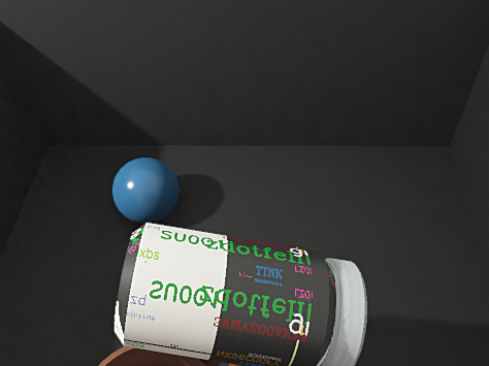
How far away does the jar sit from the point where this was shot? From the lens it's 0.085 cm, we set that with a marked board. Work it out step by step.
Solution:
0.085 cm can't be right, so I'll go by the picture.
Real size ≈ 11.7 cm
Endpoints: (121, 282), (365, 322)
Apparent size = √((365 − 121)² + (322 − 282)²) = 247 px
Focal length ≈ 490 px
Distance from the camera = focal length × real size / apparent size = 490 × 11.7 / 247 = 23.2 cm
